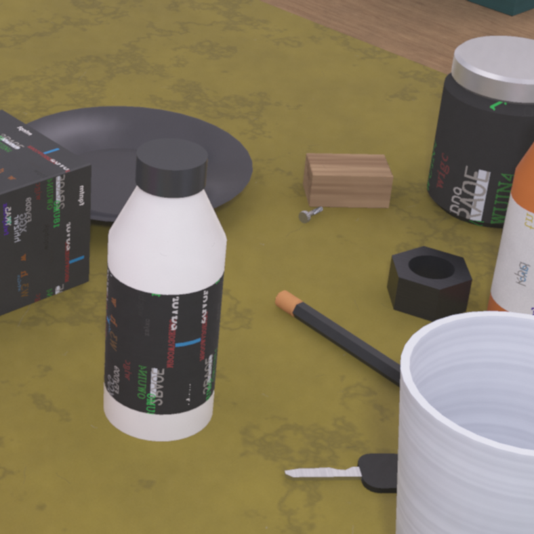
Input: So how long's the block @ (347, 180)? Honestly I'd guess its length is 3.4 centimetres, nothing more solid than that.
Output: about 5.2 centimetres
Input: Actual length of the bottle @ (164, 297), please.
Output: about 13.8 centimetres
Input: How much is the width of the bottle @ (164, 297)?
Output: about 5 centimetres
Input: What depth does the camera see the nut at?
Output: about 69.5 centimetres
